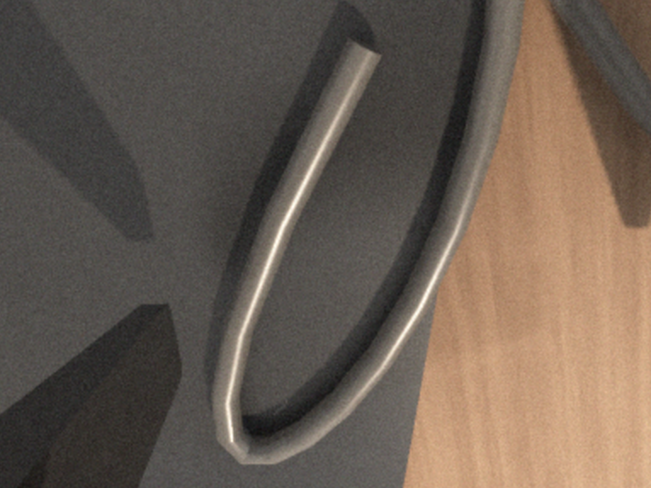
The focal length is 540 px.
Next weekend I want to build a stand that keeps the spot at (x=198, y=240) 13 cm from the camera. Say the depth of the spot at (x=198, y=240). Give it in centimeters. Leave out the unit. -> 10.4
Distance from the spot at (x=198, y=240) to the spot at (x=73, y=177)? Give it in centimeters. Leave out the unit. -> 2.4
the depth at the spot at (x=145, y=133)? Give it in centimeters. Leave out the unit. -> 9.5
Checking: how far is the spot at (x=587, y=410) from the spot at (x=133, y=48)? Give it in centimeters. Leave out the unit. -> 11.3
